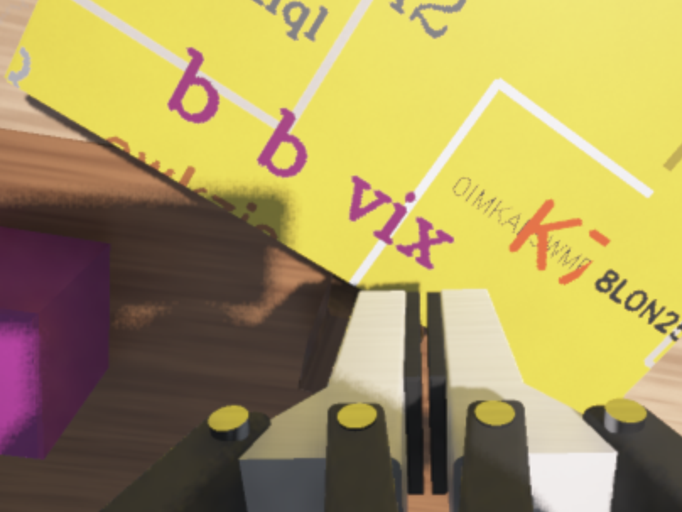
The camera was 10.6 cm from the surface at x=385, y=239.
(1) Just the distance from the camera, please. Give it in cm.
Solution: 10.6 cm
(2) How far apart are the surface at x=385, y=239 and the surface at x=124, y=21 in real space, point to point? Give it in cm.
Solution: 5.1 cm
